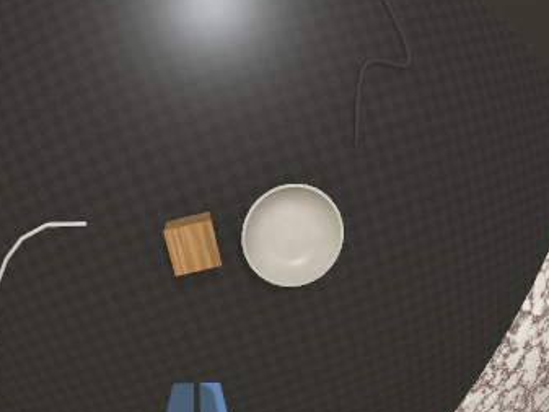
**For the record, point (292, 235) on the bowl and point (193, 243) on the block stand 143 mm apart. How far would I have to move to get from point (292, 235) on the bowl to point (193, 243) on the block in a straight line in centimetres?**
Straight-line distance, point (292, 235) on the bowl to point (193, 243) on the block: 14.3 cm.

